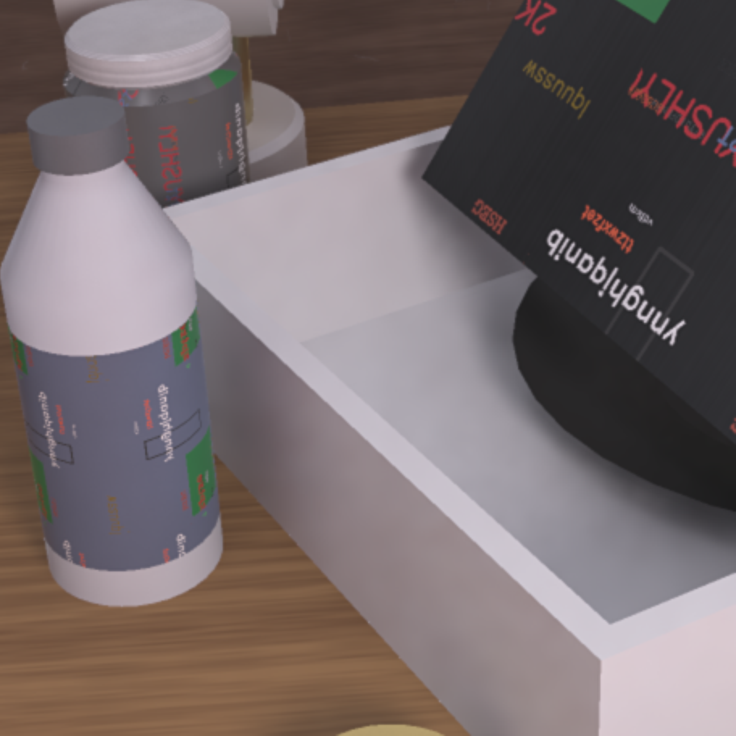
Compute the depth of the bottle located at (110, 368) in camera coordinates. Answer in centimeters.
55.2 centimetres

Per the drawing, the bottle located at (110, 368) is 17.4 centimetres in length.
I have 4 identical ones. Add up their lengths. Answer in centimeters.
69.6 centimetres

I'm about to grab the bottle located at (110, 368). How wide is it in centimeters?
6.1 centimetres

